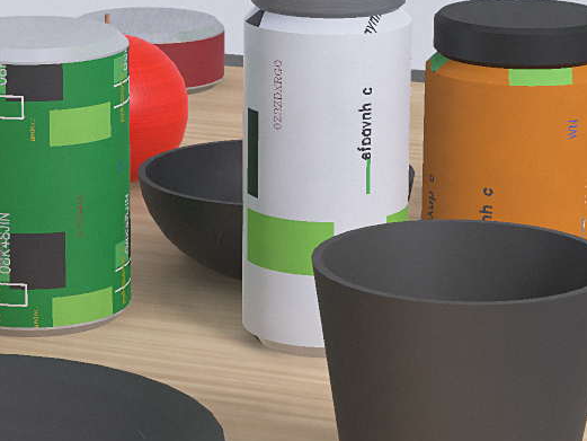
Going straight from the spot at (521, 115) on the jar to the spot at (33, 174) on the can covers 180 mm.
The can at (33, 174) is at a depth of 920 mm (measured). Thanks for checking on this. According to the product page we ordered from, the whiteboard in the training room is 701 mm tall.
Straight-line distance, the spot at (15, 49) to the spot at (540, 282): 240 mm.
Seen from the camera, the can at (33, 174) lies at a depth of 920 mm.
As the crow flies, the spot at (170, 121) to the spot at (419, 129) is 184 mm.
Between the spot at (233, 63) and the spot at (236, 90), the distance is 4461 mm.
